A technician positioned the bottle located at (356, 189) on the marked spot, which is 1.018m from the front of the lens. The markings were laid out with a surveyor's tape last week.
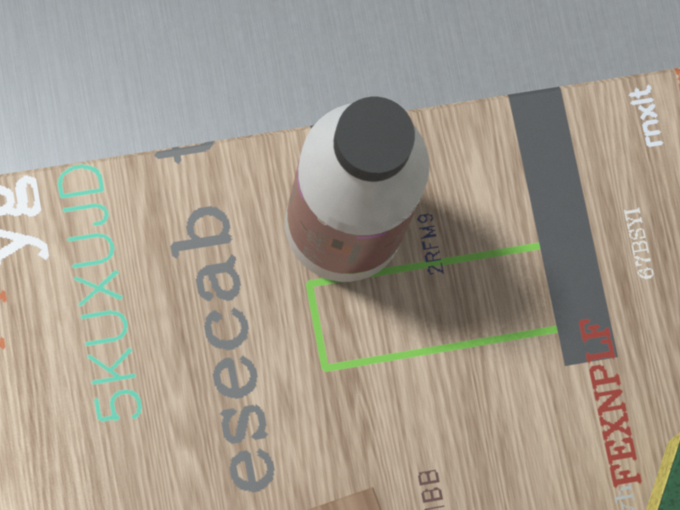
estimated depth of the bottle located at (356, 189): 1.018m.
